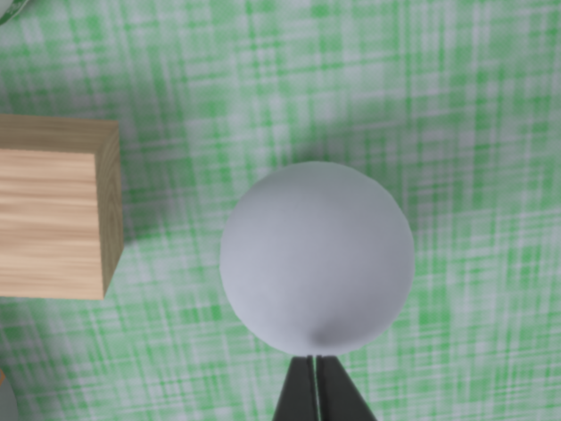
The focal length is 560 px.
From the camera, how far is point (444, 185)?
7.5 inches
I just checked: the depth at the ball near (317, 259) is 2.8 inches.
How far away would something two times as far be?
5.6 inches
